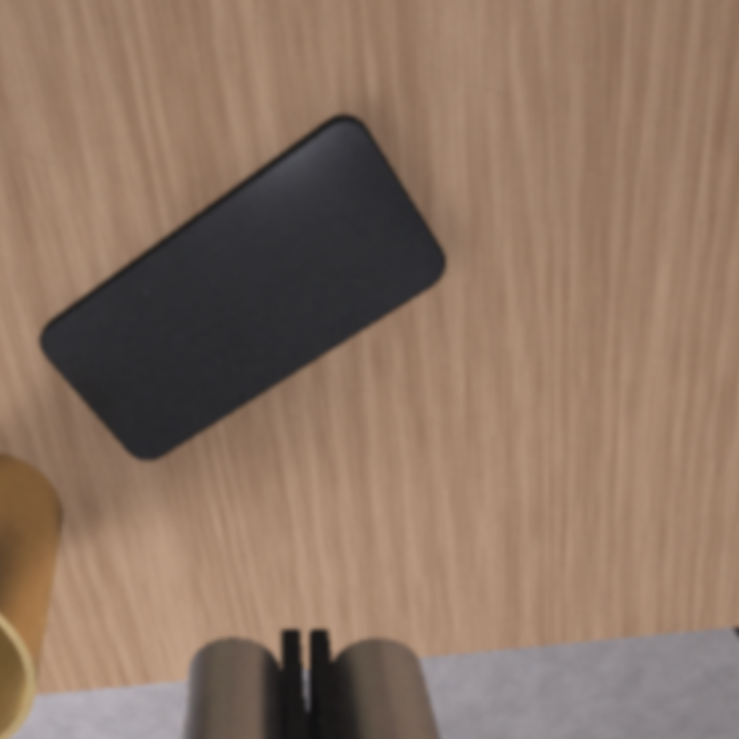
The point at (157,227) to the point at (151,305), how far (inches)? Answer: 1.1 inches
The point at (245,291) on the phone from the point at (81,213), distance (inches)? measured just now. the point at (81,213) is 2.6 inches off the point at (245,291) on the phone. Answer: 2.6 inches
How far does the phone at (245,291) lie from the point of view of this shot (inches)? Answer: 12.5 inches
